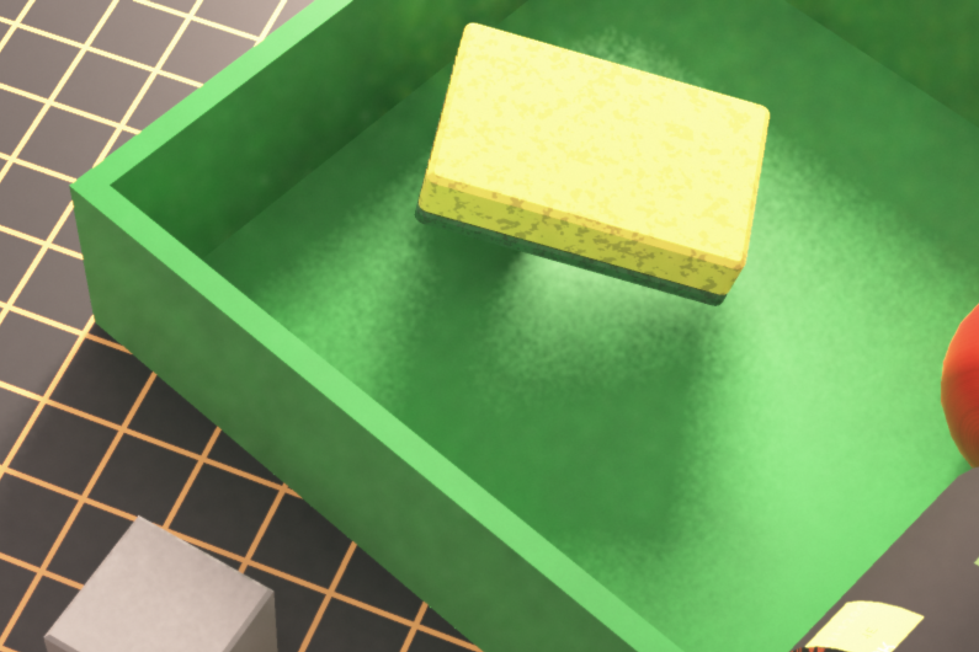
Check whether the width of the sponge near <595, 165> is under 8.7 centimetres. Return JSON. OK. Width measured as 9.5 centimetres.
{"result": false}
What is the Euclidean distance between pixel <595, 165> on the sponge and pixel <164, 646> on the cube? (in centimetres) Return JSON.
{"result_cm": 28.7}
